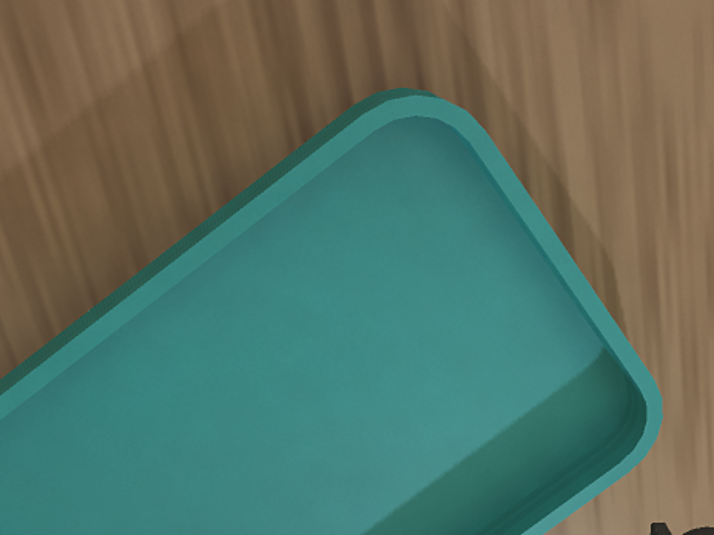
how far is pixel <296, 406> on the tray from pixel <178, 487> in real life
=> 3.2cm.
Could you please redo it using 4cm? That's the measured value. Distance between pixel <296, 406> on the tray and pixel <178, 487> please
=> 4cm.
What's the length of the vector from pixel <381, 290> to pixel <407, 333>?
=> 1.5cm.
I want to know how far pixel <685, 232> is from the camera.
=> 22.7cm.
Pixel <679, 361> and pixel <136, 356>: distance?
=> 15.6cm.
